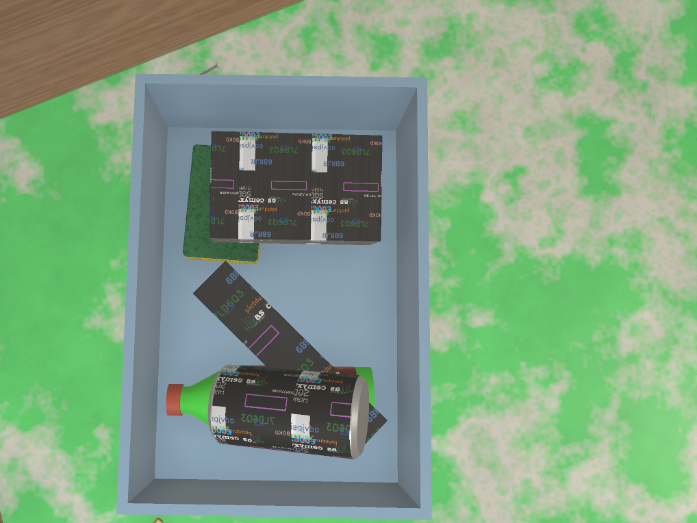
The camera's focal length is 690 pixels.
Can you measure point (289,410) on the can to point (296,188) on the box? 208 mm
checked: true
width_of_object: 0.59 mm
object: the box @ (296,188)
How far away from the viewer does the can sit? 534 mm
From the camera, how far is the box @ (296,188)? 630 mm
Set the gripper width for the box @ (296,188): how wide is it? That 0.59 mm doesn't fit this picture. I'd estimate 101 mm.
